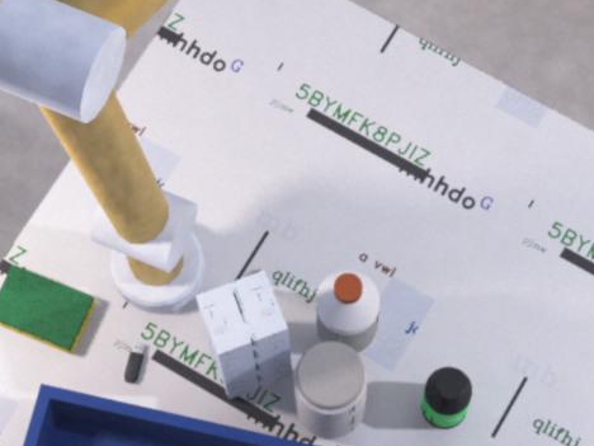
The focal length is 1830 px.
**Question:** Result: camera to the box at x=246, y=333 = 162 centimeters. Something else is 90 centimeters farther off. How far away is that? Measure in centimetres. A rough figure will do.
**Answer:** 252

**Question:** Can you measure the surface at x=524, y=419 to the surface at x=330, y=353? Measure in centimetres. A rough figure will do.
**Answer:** 23

